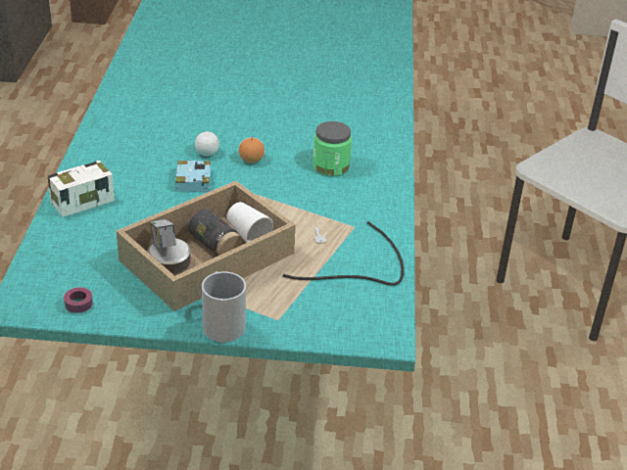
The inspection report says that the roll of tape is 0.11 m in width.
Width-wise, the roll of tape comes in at 0.11 m.
